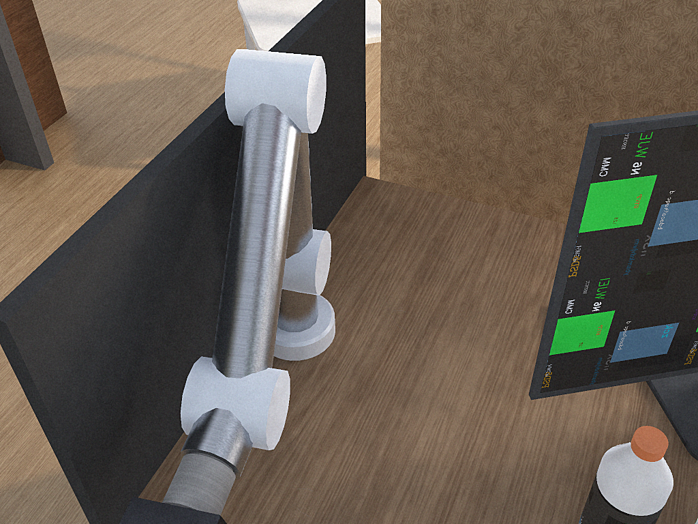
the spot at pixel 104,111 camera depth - 2.875 m
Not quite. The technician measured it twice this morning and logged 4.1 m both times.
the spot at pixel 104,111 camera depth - 4.1 m
